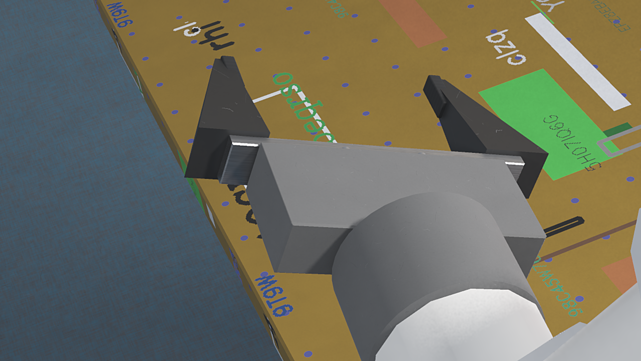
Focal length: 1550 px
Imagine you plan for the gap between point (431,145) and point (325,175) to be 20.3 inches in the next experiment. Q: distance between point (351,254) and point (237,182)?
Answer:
They're about 2.7 inches apart.
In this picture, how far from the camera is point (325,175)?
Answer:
It's 23.9 inches away.
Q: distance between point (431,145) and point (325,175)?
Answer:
Just about 20.7 inches.
